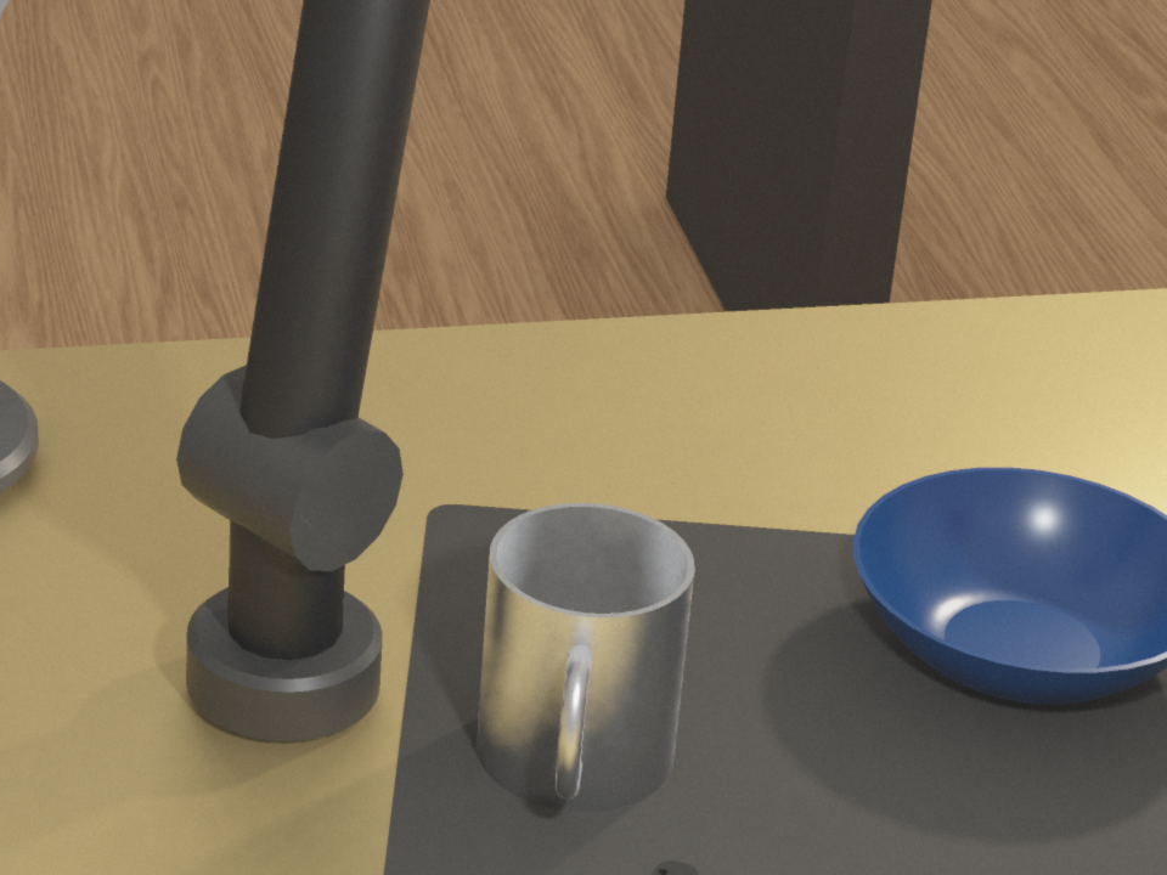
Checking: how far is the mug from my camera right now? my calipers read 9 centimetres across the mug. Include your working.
Physical span = 9.0 cm (given)
Endpoints: (482, 650), (684, 664)
Span in pixels = √((684 - 482)² + (664 - 650)²) = 202 px
Focal length ≈ 3250 px
Depth = focal length · physical span / span in pixels = 3250 · 9.0 / 202 = 144.8 cm
